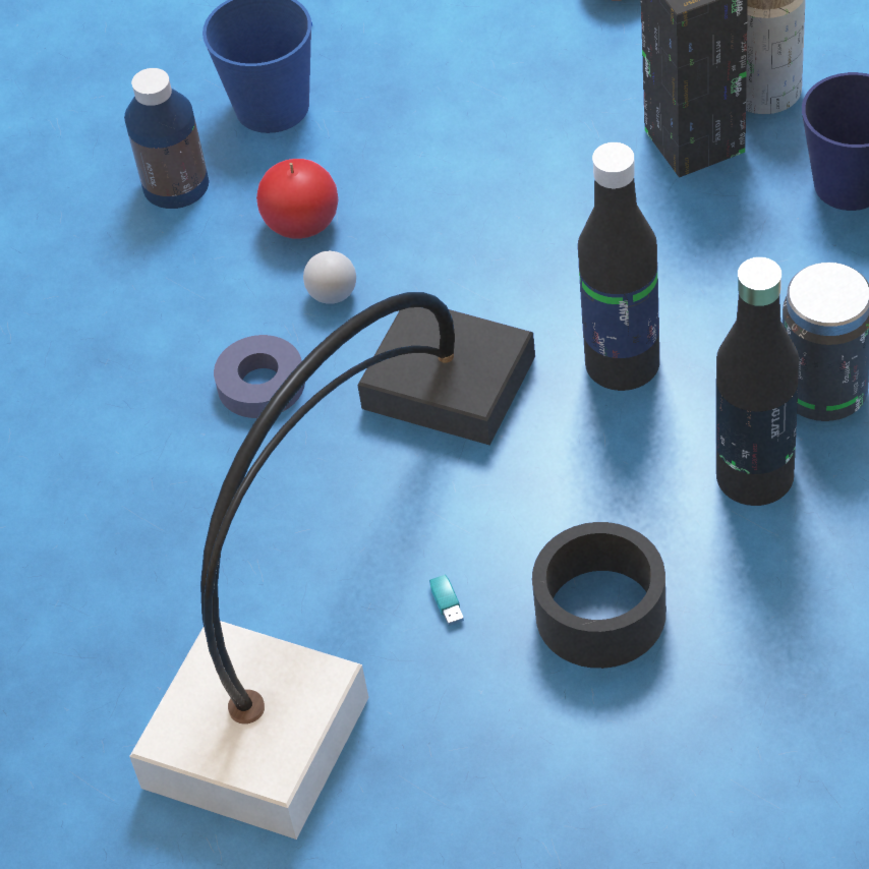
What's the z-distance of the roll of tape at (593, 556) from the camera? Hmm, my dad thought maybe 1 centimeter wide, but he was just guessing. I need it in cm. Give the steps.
True size ≈ 9.4 cm
Edge pixels: (534, 597), (665, 592)
Apparent size = sqrt((665 - 534)^2 + (597 - 592)^2) = 131 px
Focal length ≈ 2460 px
Depth = focal length * true size / apparent size = 2460 * 9.4 / 131 = 176.5 cm
